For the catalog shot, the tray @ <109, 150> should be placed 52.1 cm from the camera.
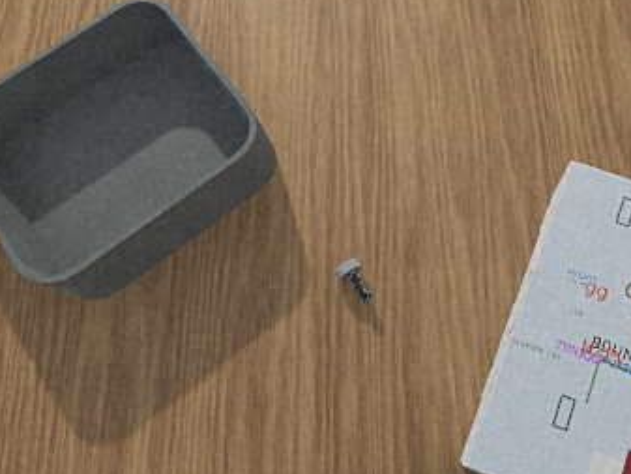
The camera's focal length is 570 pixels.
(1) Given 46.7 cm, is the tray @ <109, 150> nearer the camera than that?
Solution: yes
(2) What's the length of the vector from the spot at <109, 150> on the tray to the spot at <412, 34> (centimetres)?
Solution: 20.1
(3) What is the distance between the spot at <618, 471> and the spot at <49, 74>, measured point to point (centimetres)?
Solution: 36.9
